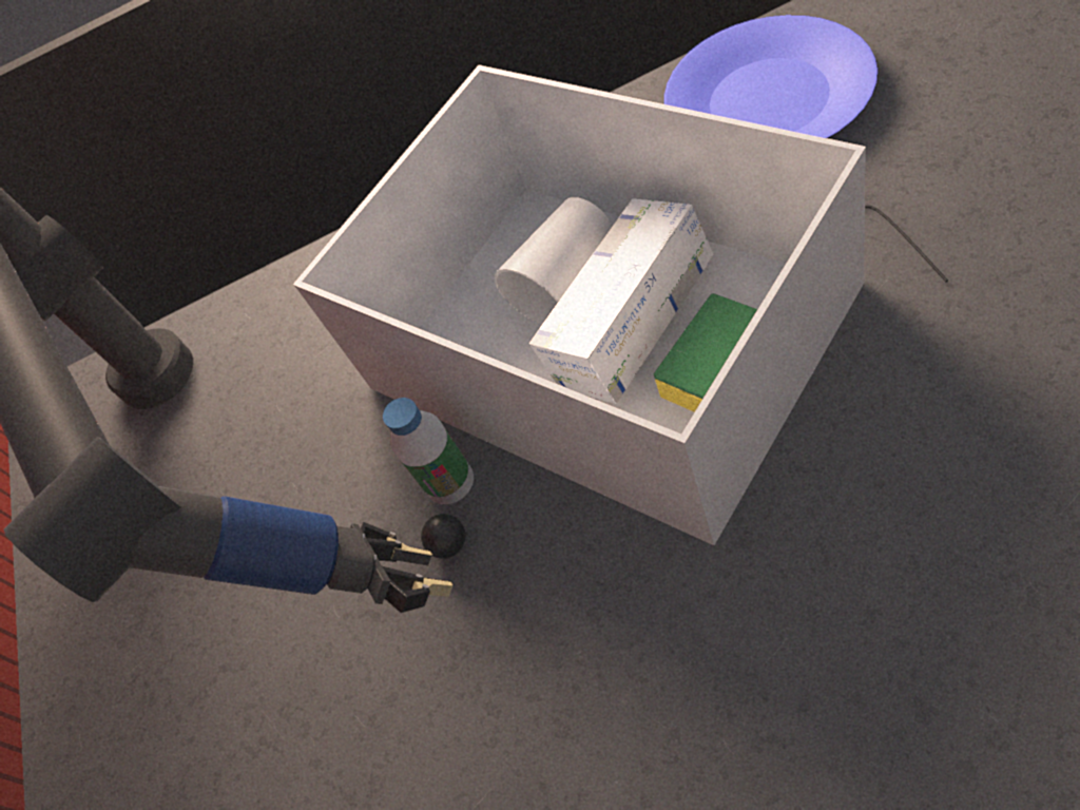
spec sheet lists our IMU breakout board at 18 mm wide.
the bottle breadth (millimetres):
46
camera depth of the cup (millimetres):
917
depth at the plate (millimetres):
1079
